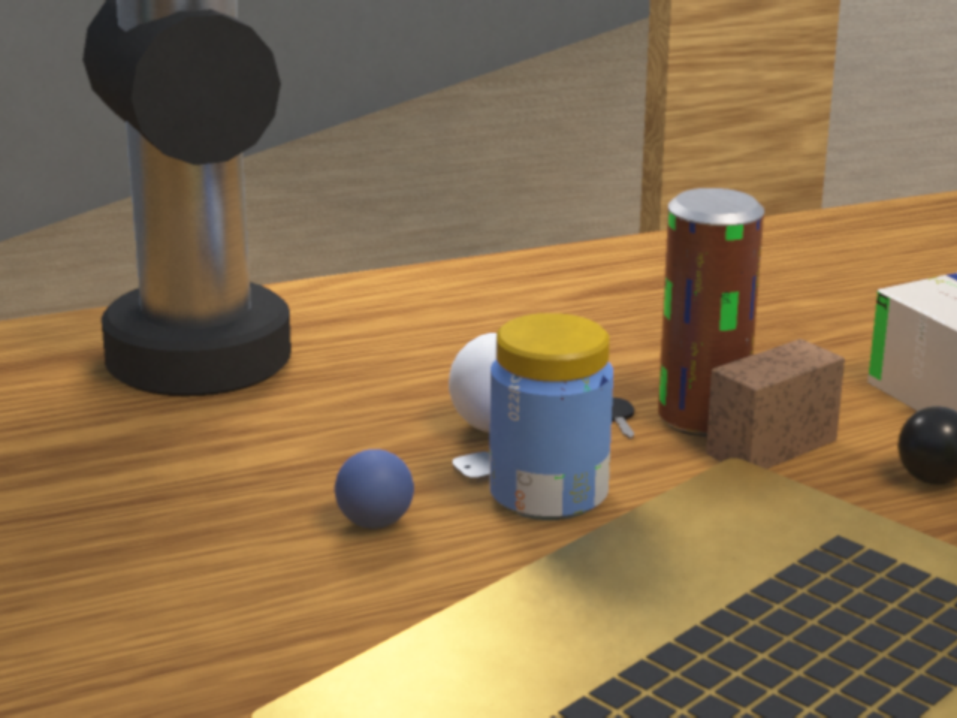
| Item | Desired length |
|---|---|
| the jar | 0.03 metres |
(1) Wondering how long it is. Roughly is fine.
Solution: Somewhere around 0.11 metres.
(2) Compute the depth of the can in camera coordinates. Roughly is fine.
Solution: Maybe 0.94 metres.
